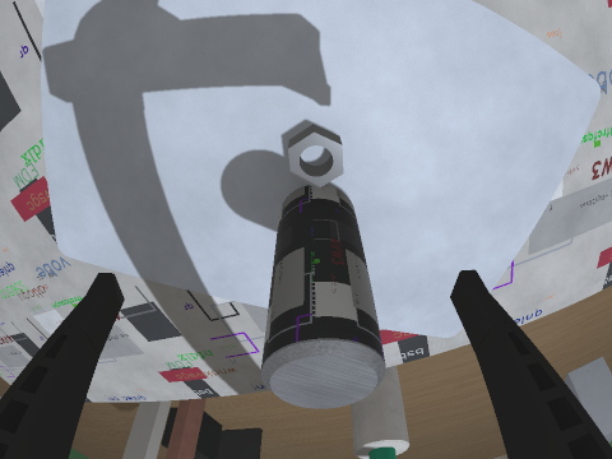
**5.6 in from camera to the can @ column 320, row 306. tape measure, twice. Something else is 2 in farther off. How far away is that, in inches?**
7.6 in

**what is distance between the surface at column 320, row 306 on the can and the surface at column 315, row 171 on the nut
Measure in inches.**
4.2 in

